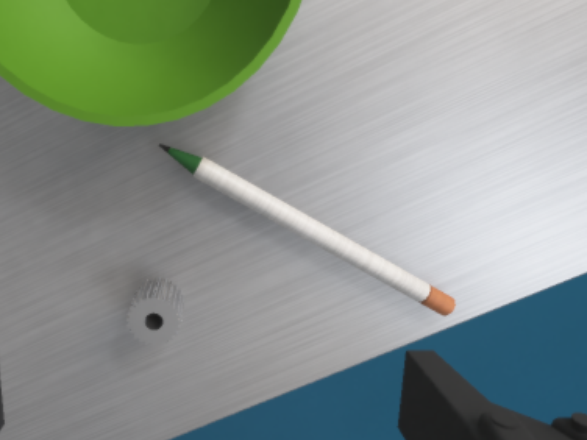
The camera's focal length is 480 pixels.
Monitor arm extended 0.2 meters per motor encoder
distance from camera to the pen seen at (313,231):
0.185 meters
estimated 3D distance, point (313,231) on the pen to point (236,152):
0.041 meters
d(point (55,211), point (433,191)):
0.146 meters
